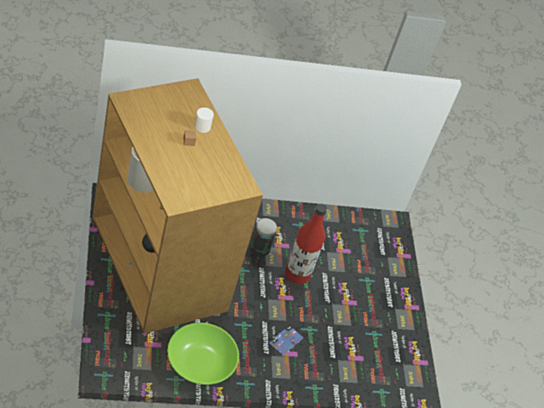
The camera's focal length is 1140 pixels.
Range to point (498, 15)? 567 cm.
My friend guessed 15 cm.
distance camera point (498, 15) 567 cm.
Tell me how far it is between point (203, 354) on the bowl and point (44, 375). 103 cm.
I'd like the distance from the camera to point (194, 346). 305 cm.
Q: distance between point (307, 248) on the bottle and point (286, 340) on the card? 26 cm.
